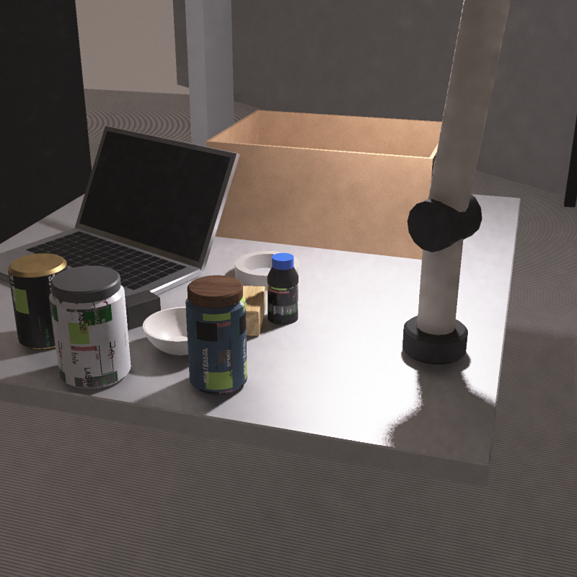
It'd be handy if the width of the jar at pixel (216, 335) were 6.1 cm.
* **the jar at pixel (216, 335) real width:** 6.7 cm
